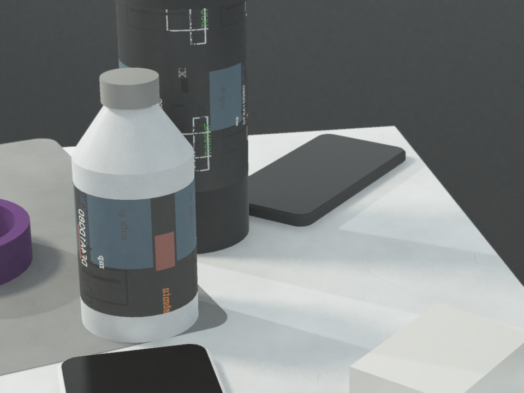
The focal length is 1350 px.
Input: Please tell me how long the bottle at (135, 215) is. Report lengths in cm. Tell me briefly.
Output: That's around 14.3 centimeters.
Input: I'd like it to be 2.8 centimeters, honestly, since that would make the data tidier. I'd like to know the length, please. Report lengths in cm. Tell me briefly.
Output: That's around 14.3 centimeters.
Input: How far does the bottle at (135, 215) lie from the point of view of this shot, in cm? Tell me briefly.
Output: I'd say 67.9 centimeters.
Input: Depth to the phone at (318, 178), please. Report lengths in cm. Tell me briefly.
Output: Somewhere near 90.2 centimeters.
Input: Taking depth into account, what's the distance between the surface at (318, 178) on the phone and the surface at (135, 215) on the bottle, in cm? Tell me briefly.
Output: About 24.6 centimeters, straight-line.
